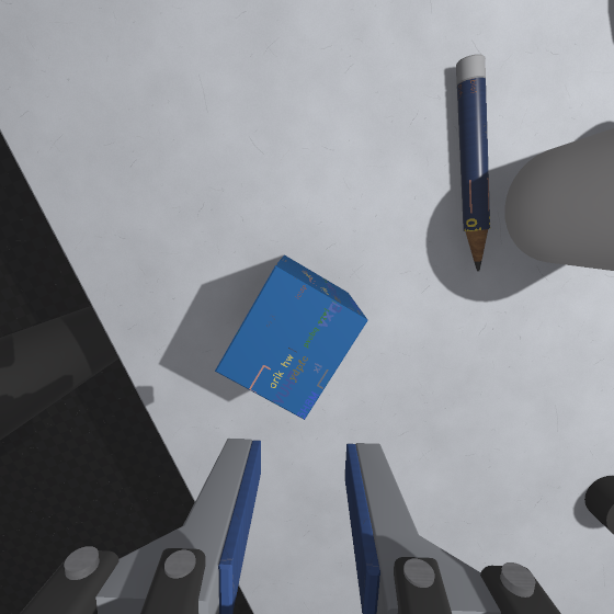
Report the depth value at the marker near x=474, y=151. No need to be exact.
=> 24 cm
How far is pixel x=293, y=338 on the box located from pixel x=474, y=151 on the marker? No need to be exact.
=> 17 cm
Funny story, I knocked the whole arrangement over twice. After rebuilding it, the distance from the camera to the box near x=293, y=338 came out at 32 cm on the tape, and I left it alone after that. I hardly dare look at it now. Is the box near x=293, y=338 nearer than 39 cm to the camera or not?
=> Yes
